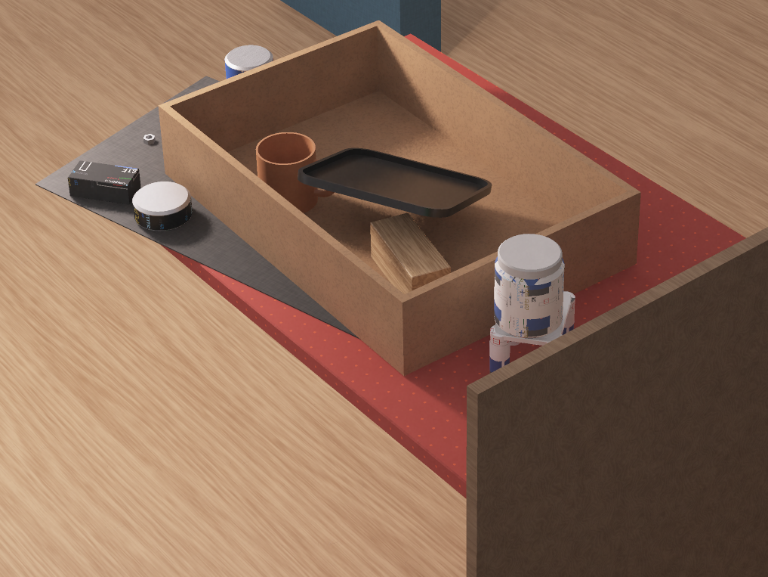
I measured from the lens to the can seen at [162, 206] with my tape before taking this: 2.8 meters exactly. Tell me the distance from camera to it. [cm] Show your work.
Depth ~ 280.0 cm (your figure)
So the depth is 280.0 cm.
